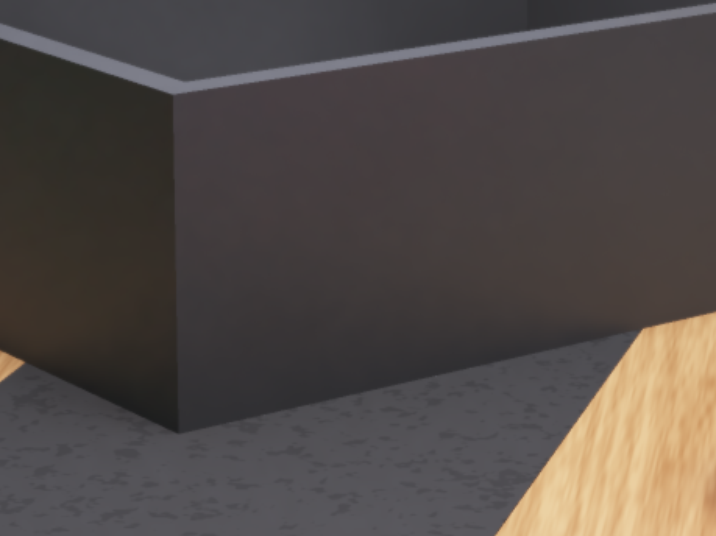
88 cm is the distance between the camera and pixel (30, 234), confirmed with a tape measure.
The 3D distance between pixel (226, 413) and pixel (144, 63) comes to 25 cm.
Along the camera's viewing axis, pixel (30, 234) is 88 cm out.
